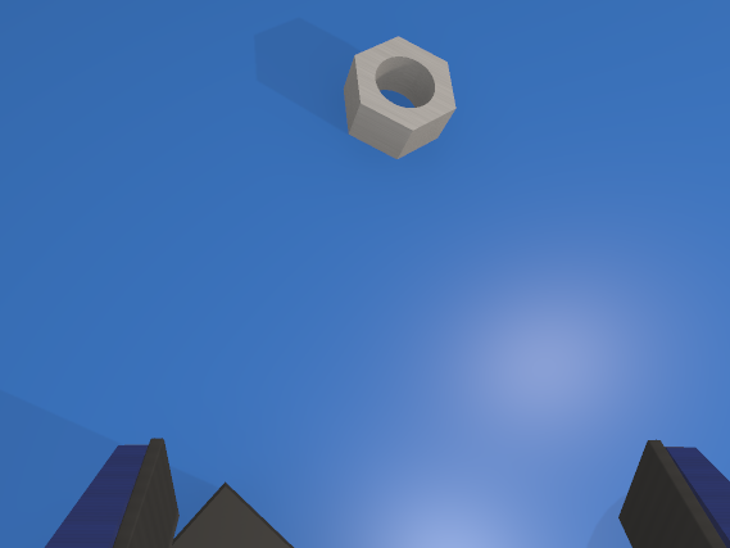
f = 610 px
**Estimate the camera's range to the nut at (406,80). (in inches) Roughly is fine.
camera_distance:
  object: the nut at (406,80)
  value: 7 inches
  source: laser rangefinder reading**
7

